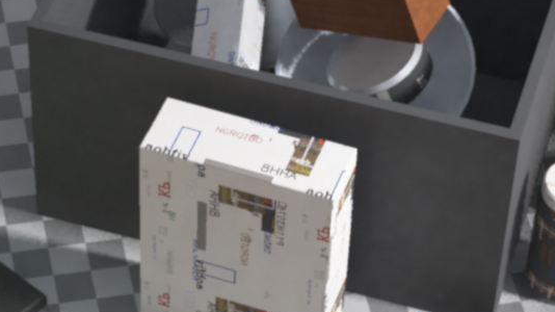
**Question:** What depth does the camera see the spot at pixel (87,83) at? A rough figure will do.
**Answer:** The spot at pixel (87,83) has a depth from the camera of 1.9m.

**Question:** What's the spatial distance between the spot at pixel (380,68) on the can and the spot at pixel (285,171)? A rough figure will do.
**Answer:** The Euclidean distance from the spot at pixel (380,68) on the can to the spot at pixel (285,171) measures 0.2m.

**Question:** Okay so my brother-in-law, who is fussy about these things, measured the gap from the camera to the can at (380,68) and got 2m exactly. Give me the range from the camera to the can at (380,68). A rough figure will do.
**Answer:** The range from the camera to the can at (380,68) is 2m.

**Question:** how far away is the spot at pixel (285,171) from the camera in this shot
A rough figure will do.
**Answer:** Along the camera's viewing axis, the spot at pixel (285,171) is 1.8m out.

